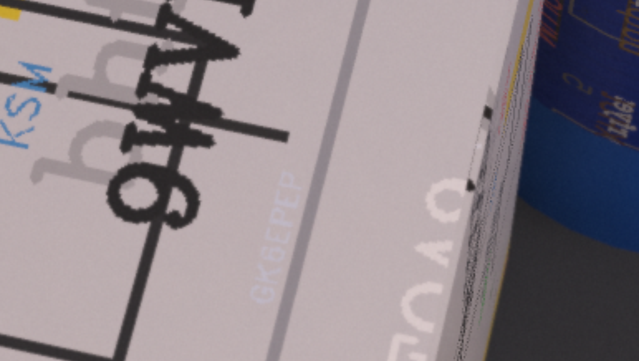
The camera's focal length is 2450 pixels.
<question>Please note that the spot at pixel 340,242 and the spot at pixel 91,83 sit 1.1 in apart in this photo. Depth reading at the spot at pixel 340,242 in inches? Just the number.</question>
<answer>8.7</answer>
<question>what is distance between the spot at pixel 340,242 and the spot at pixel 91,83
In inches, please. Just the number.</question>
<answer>1.1</answer>
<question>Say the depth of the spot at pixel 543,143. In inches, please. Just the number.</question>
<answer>14.4</answer>
